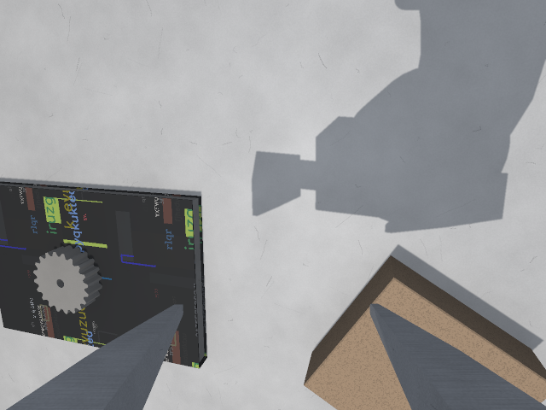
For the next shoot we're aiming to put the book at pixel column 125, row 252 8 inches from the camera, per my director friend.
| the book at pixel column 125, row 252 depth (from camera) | 11 inches |
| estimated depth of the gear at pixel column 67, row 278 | 11 inches |
